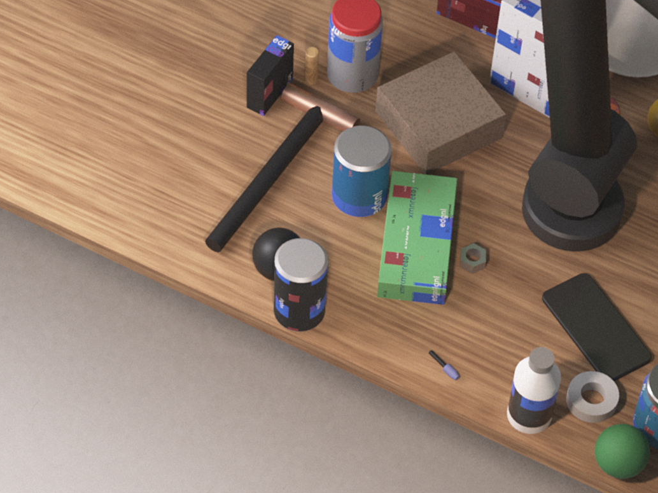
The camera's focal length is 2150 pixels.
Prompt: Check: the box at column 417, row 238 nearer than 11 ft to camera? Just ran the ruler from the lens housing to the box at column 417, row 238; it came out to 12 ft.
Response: no

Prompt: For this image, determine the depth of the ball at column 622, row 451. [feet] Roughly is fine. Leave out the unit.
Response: 11

